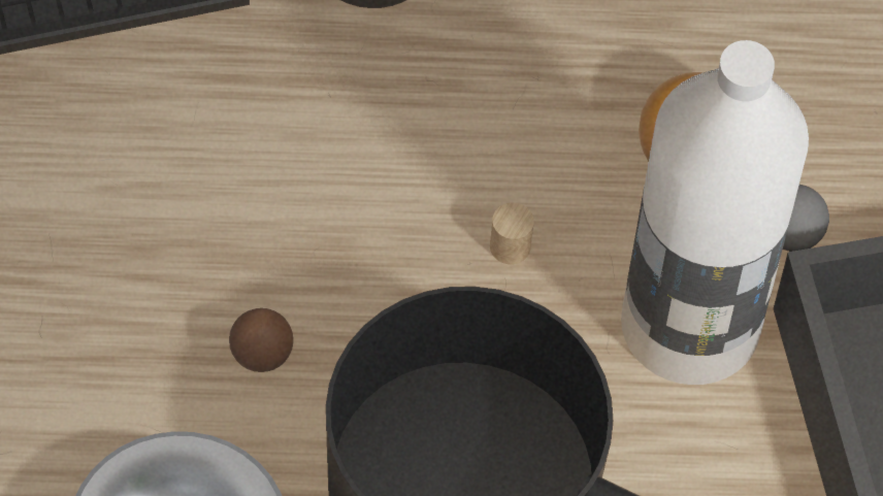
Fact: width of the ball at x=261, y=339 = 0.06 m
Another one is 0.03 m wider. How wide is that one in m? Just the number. 0.09
